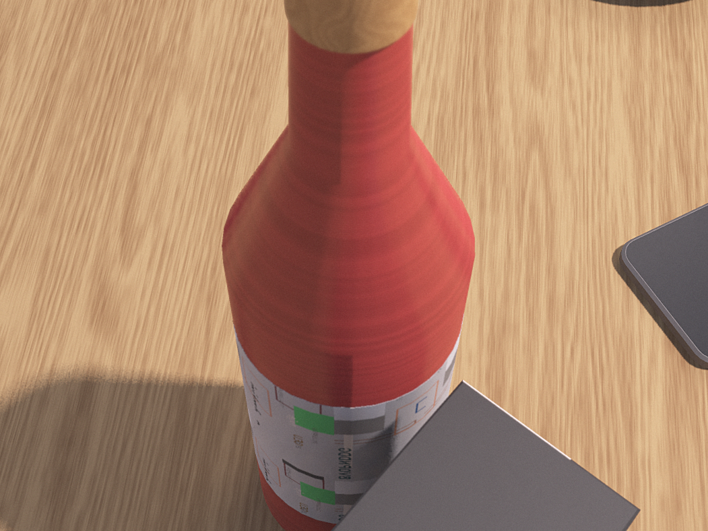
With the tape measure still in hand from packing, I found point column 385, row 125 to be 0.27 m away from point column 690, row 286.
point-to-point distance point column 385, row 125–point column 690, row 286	0.27 m.
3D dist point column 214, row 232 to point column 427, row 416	0.186 m.
